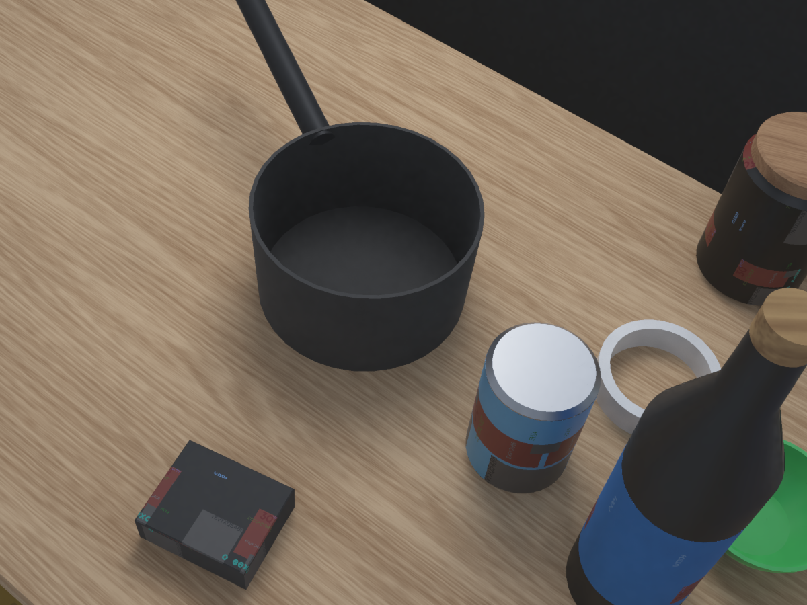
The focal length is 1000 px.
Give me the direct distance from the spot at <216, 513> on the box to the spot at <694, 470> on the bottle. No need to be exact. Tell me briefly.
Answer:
Roughly 31 cm.
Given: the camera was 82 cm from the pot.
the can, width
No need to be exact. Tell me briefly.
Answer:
7 cm wide.
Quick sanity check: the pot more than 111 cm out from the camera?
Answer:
No
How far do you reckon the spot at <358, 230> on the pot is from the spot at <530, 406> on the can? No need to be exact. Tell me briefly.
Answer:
Straight line: 27 cm.
